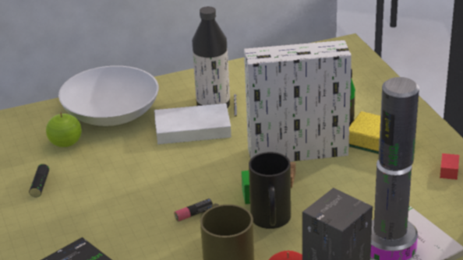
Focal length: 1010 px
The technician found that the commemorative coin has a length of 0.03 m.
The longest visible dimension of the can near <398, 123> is 0.14 m.
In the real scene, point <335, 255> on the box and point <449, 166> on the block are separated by 0.47 m, point to point.
